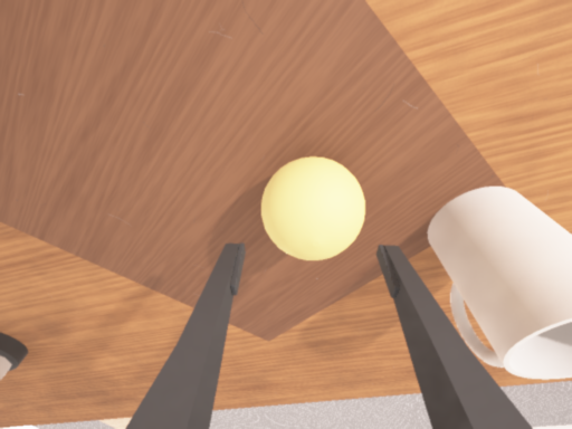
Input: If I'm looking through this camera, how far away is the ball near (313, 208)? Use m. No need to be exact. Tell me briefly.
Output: The camera is separated from the ball near (313, 208) by 0.14 metres.
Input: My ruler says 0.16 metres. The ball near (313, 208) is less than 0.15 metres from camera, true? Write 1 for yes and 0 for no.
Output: 0
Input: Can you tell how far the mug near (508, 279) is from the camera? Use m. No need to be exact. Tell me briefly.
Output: The mug near (508, 279) has a depth from the camera of 0.17 metres.
